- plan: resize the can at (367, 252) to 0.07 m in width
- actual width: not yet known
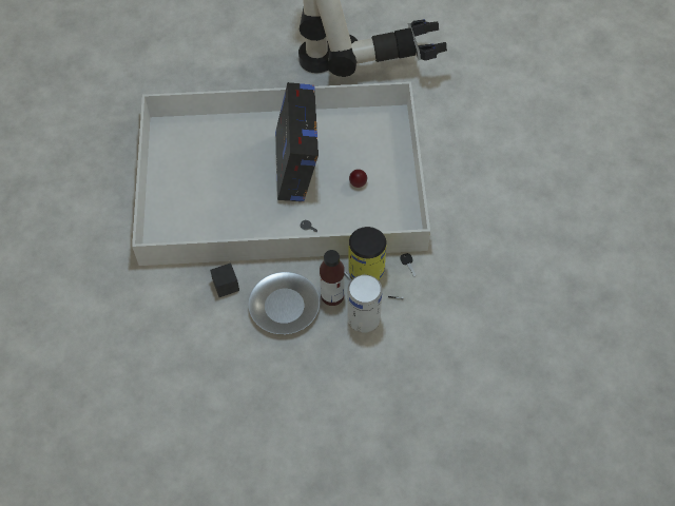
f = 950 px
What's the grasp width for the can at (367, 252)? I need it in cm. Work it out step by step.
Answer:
Distance ≈ 185.4 cm
Endpoints: (349, 253), (385, 253)
Size in the image = 385 − 349 = 36 px
Physical size = distance × size in the image / focal length = 185.4 × 36 / 950 = 7.0 cm
